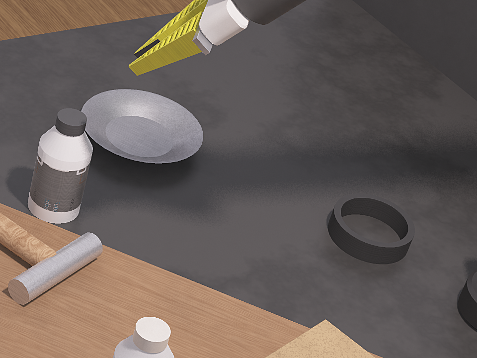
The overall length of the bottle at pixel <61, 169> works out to 0.12 metres.
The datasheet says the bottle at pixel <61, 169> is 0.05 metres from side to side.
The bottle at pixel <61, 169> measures 0.05 metres across.
